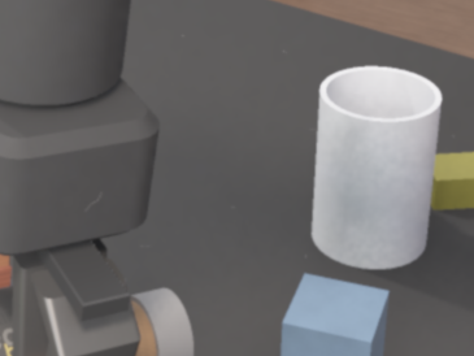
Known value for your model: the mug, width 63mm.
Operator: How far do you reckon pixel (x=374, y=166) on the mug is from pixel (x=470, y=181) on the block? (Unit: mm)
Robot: Roughly 105mm
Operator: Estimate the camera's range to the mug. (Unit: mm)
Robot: Roughly 662mm
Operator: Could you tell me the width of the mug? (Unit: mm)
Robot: 63mm
